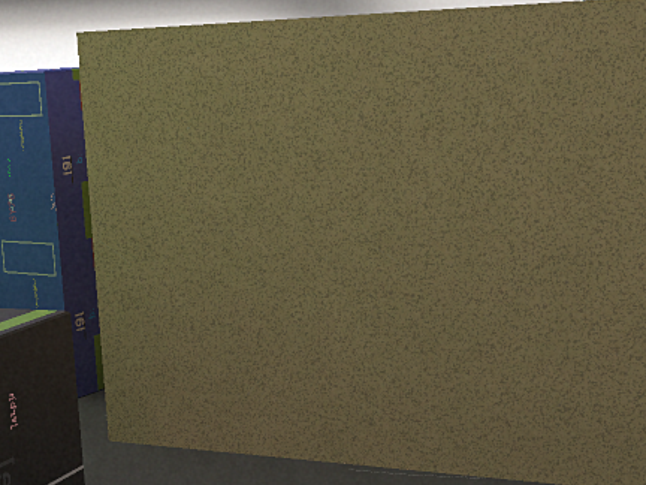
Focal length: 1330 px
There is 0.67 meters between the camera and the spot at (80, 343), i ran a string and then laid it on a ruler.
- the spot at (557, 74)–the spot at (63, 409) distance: 0.22 meters
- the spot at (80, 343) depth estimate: 0.67 meters
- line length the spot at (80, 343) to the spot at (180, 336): 0.12 meters
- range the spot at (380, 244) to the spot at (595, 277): 0.09 meters
